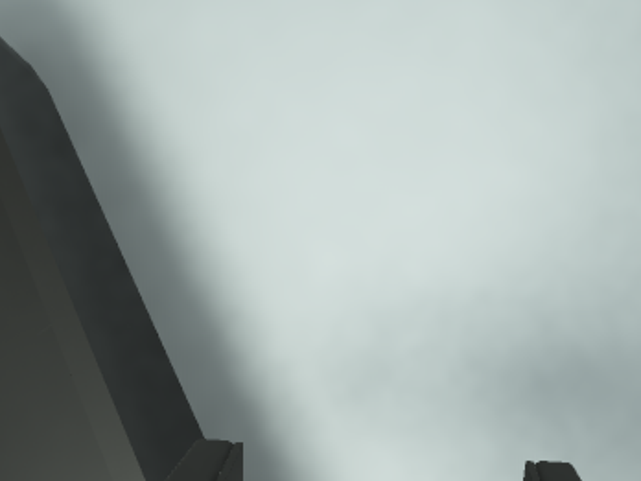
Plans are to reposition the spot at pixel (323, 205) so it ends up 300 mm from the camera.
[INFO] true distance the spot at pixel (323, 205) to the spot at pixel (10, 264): 114 mm
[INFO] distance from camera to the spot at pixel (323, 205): 228 mm
